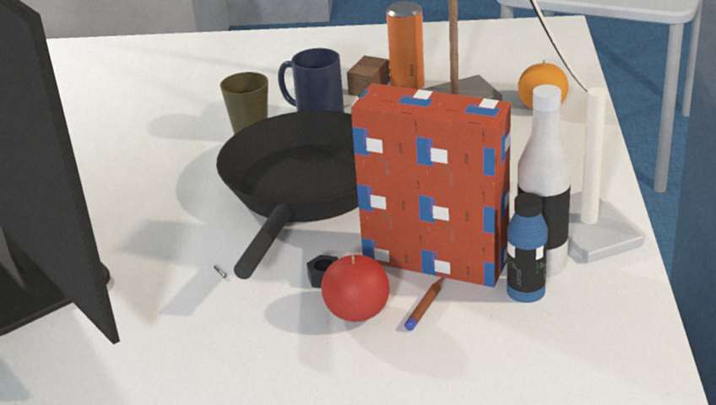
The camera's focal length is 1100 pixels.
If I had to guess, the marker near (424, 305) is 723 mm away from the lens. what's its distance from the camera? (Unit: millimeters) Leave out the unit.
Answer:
1243
